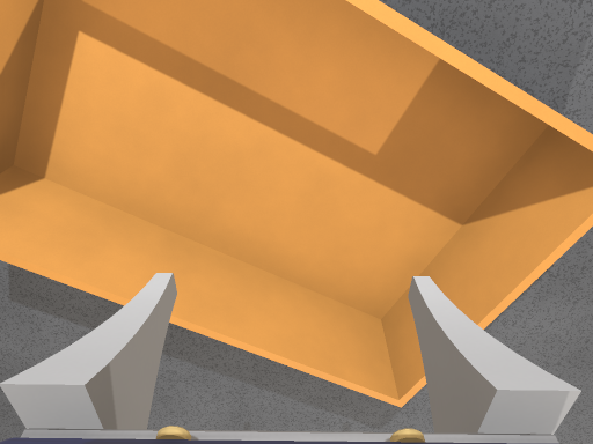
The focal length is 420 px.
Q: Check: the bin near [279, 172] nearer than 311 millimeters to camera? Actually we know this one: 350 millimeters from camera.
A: no
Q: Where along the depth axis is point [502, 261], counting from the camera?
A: approx. 310 millimeters
